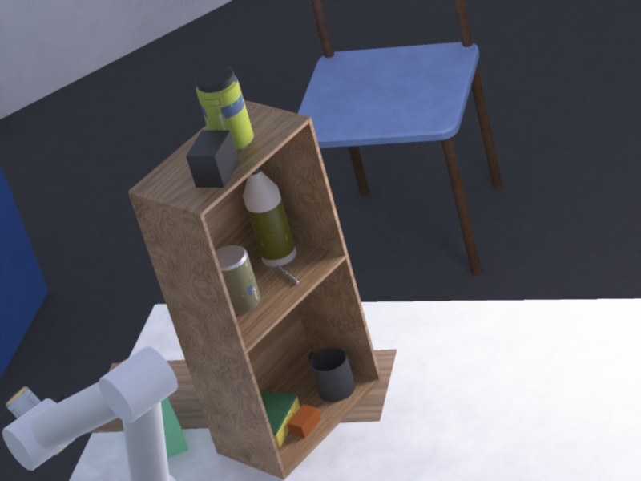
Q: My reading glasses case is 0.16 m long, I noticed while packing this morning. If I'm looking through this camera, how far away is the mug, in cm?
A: 401 centimetres.
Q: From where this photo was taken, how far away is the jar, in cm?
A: 362 centimetres.
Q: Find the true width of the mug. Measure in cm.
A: 7 centimetres.
